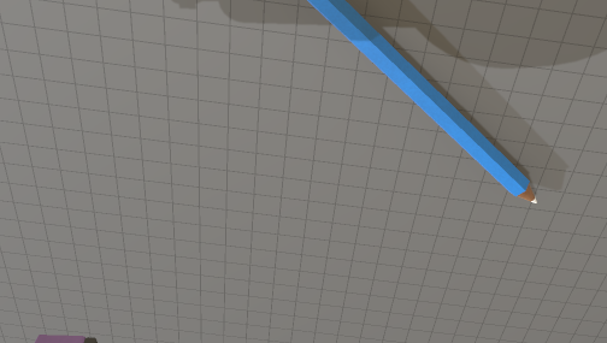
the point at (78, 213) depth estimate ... 0.31 metres
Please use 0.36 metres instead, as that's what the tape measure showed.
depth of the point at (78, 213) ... 0.36 metres
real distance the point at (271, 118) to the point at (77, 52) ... 0.07 metres
